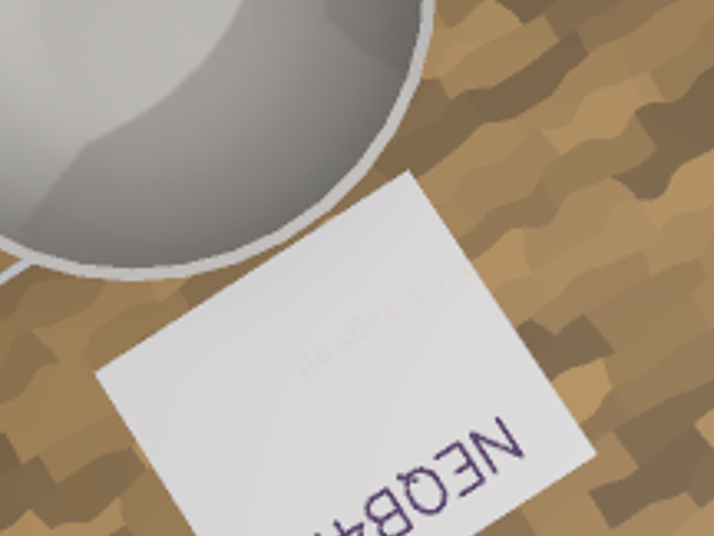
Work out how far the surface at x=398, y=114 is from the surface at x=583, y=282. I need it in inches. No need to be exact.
3
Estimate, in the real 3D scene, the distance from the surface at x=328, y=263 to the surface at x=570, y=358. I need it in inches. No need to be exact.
3
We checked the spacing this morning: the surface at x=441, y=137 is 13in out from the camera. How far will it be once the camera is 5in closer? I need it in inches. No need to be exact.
8
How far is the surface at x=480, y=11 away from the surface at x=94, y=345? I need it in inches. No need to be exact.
6
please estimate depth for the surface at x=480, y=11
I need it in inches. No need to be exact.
13
